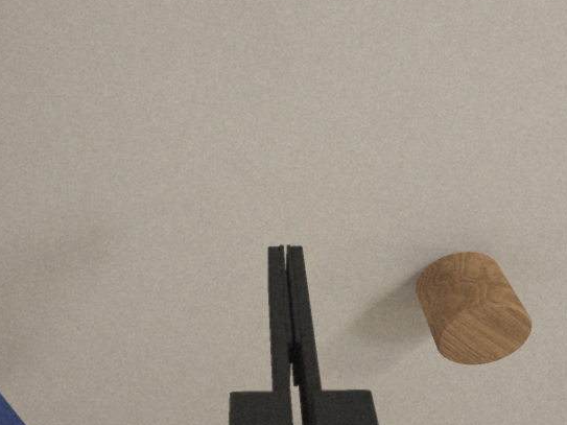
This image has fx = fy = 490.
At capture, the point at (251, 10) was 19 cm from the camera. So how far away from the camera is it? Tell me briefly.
The camera sees the point at (251, 10) at a depth of 19 cm.

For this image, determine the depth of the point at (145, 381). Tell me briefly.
The distance between the lens and the point at (145, 381) is 32.7 cm.

